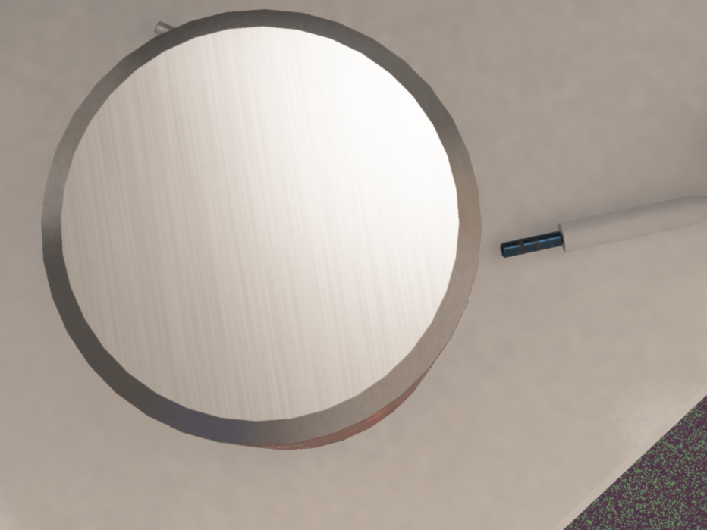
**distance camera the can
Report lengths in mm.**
About 302 millimeters.

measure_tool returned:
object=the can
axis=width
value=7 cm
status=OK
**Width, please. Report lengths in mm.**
70 millimeters.

